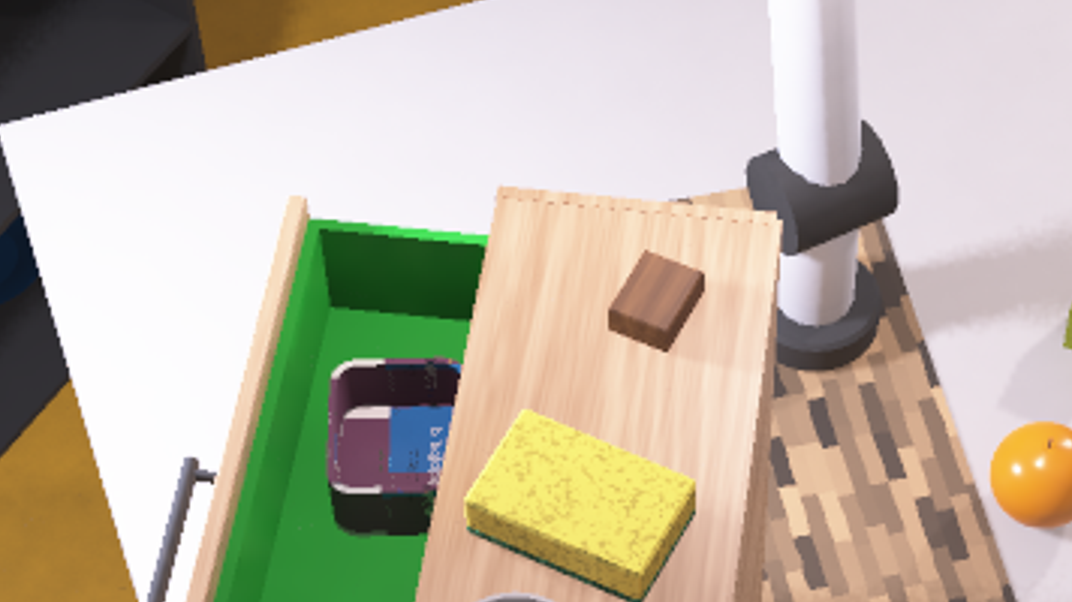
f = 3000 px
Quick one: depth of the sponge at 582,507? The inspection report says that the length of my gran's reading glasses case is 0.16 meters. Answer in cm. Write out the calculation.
Real size ≈ 11.7 cm
Opposite edges: (489, 466), (676, 547)
Size in pixels = √((676 − 489)² + (547 − 466)²) = 204 px
Depth = focal length × real size ÷ size in pixels = 3000 × 11.7 ÷ 204 = 172.1 cm
